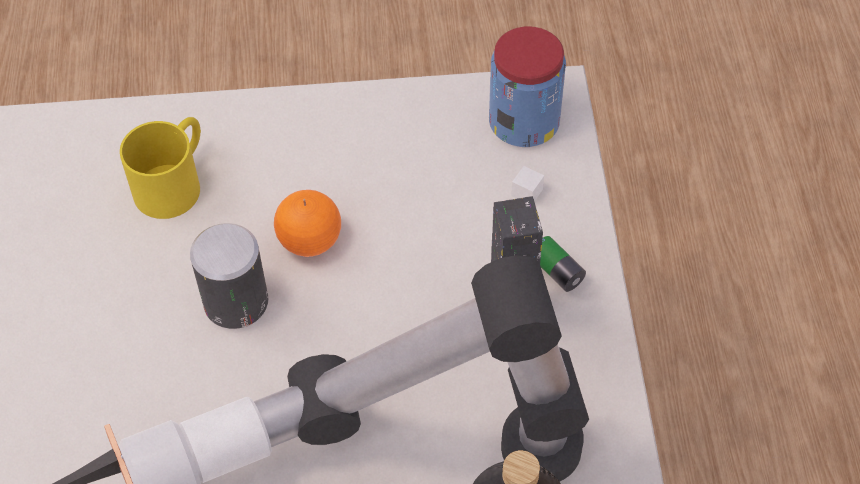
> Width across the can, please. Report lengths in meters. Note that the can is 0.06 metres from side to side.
0.06 metres
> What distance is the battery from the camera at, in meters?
approx. 1.34 metres
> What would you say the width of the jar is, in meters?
approx. 0.07 metres
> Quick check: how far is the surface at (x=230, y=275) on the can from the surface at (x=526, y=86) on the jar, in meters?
approx. 0.35 metres
